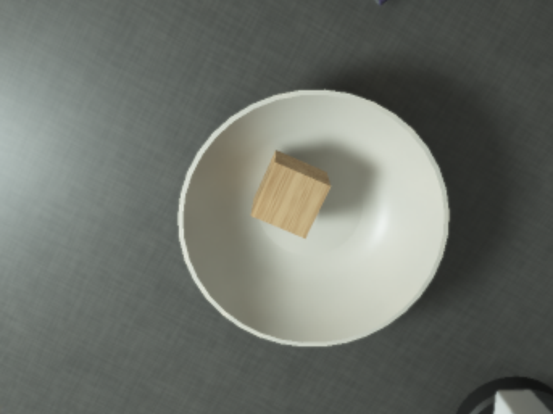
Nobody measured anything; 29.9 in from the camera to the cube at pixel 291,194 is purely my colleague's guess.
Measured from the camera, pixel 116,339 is 18.9 in away.
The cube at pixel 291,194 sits 15.7 in from the camera.
